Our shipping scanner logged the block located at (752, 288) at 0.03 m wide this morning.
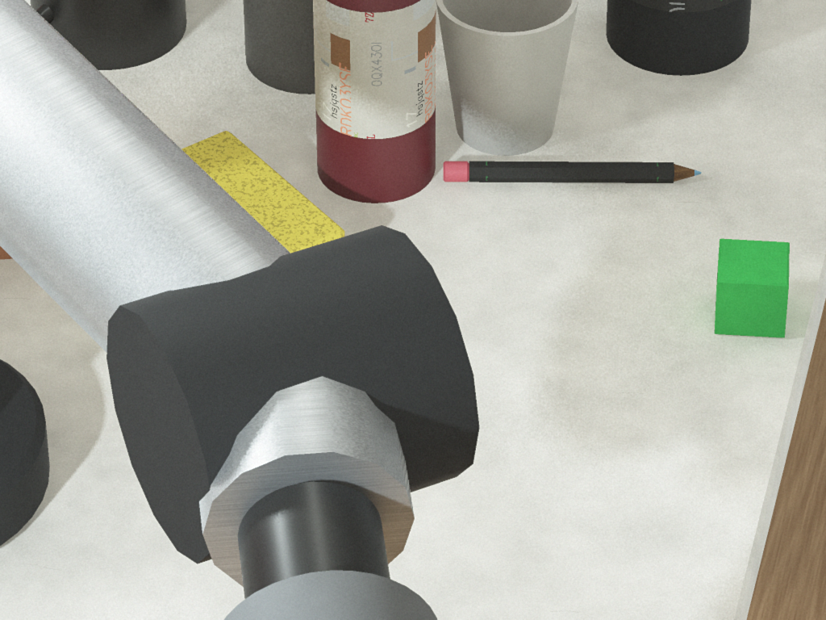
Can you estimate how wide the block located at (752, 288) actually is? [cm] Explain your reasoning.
True size ≈ 3.0 cm (as stated)
So the width is 3.0 cm.
